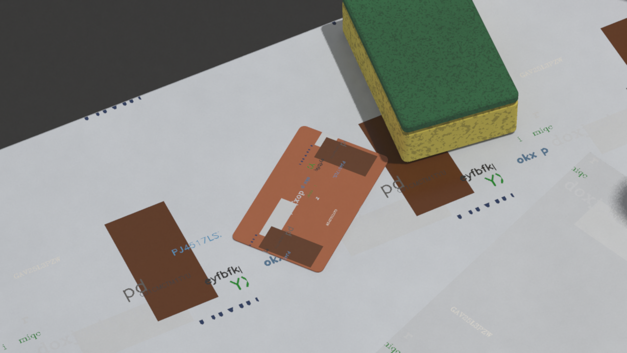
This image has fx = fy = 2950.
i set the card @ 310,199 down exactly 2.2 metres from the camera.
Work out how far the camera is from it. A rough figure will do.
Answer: 2.2 metres.
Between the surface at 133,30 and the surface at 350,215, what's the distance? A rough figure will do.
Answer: ~1.3 metres.
